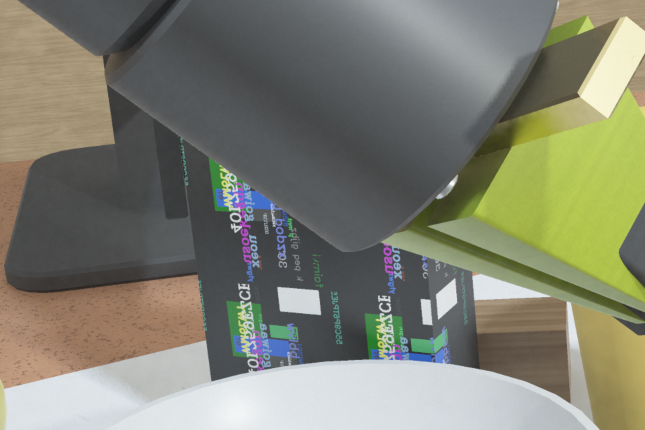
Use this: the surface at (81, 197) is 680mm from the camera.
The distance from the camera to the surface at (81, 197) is 680mm.
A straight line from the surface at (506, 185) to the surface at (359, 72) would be 24mm long.
